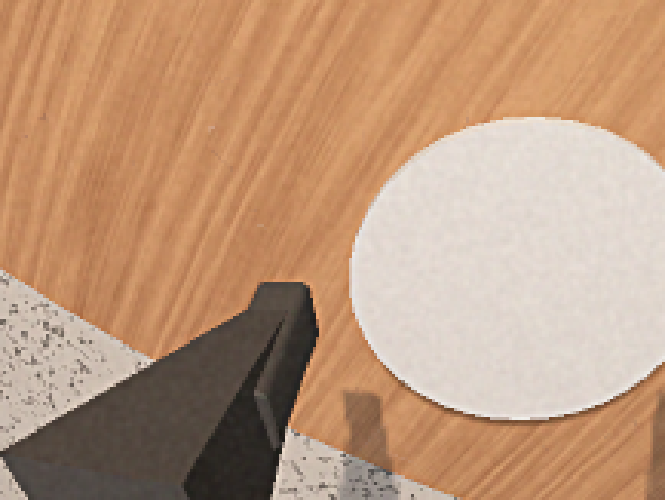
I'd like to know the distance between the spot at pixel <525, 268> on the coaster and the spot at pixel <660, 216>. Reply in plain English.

From the spot at pixel <525, 268> on the coaster to the spot at pixel <660, 216> it is 34 millimeters.

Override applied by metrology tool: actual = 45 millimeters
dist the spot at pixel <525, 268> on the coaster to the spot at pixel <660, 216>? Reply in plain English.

From the spot at pixel <525, 268> on the coaster to the spot at pixel <660, 216> it is 45 millimeters.

